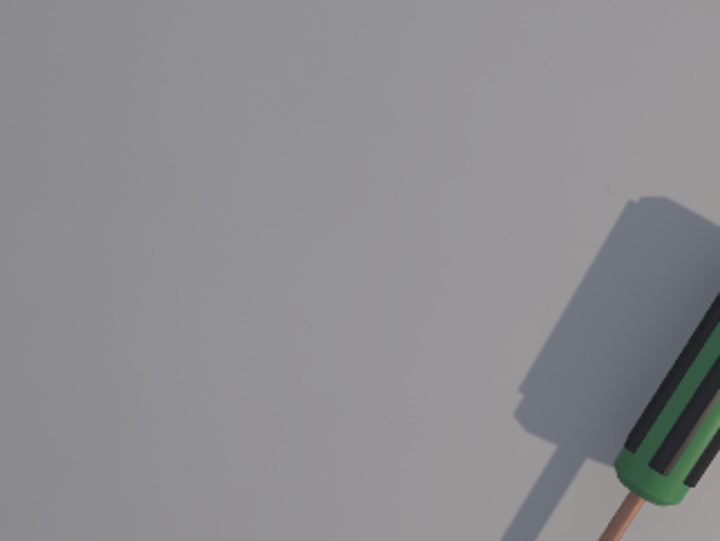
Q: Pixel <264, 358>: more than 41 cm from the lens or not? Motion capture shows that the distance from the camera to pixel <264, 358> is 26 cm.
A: No
